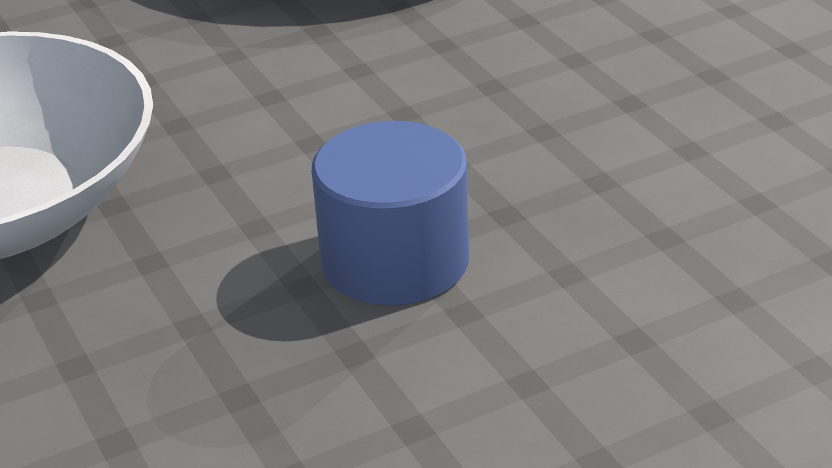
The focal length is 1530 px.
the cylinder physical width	0.048 m.
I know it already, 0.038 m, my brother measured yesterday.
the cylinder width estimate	0.038 m.
